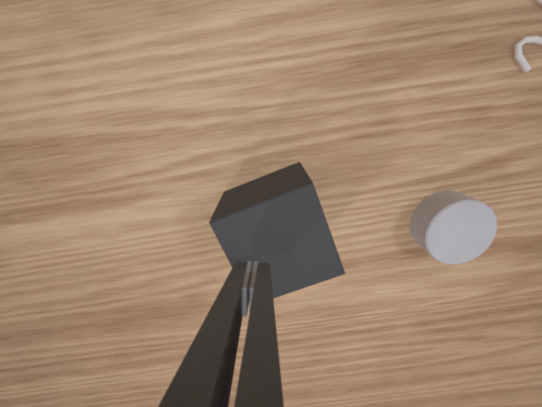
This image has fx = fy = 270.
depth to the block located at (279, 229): 13.9 centimetres
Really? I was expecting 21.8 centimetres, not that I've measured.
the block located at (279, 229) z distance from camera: 13.9 centimetres
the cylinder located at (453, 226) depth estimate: 17.6 centimetres
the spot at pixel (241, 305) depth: 11.5 centimetres
